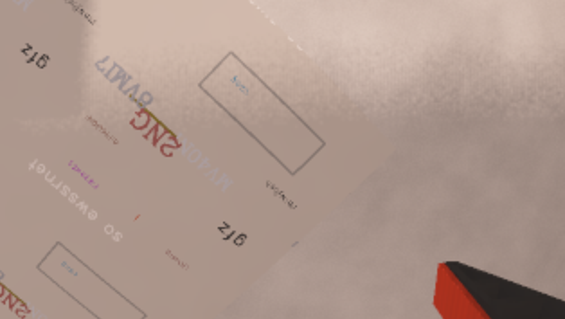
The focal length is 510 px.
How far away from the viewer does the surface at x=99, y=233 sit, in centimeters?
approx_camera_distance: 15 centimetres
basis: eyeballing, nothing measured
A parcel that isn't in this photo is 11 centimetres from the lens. The depth is 21.2 centimetres.
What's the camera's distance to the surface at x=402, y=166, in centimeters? That's 21.6 centimetres.
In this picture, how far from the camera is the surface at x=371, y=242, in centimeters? 22.4 centimetres, roughly.
